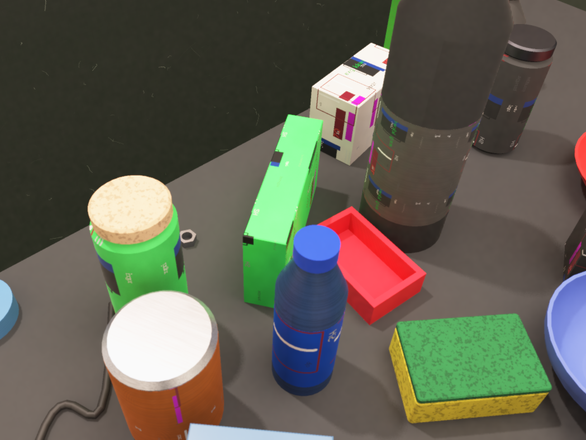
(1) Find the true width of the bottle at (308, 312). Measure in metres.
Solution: 0.049 m.
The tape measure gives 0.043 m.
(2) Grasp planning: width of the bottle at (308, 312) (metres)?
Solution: 0.043 m.
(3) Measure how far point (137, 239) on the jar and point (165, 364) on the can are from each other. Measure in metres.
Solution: 0.076 m.
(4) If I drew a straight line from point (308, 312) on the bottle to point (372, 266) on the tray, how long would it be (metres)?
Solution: 0.165 m.
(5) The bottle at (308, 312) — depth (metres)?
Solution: 0.329 m.
